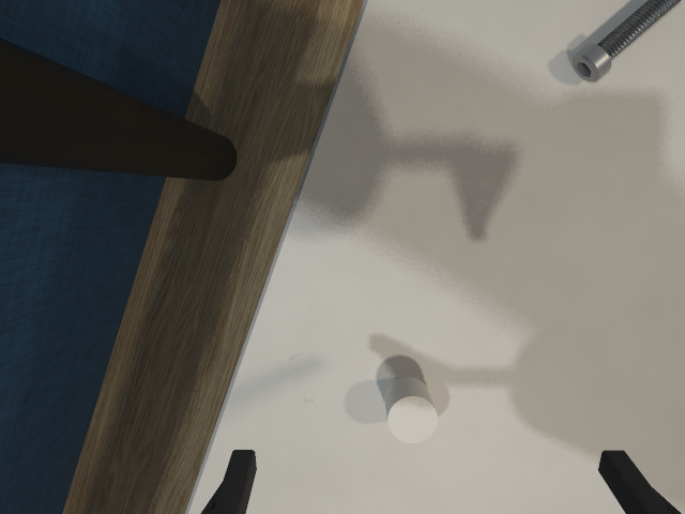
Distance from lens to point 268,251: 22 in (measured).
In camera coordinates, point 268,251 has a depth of 22 in.
